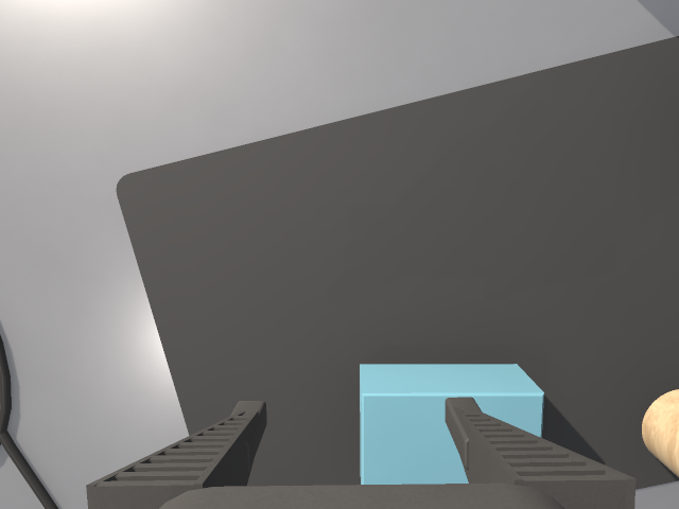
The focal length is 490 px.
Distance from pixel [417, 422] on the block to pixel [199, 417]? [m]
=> 0.114 meters
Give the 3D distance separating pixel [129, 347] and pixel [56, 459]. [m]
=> 0.076 meters
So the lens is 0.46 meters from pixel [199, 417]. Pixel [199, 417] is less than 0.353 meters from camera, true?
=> no
